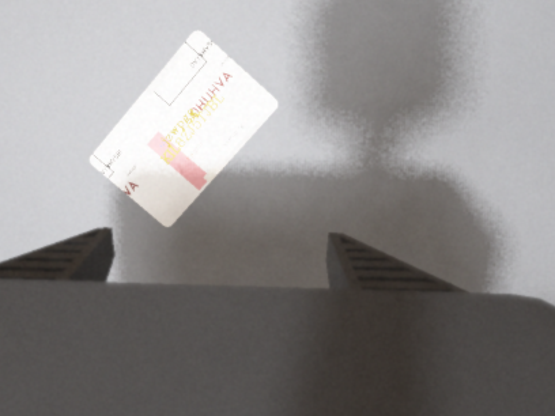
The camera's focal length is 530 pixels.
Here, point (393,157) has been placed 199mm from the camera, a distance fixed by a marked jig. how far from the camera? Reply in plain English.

Measured from the camera, point (393,157) is 199mm away.

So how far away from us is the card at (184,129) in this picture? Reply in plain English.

The range from the camera to the card at (184,129) is 193mm.

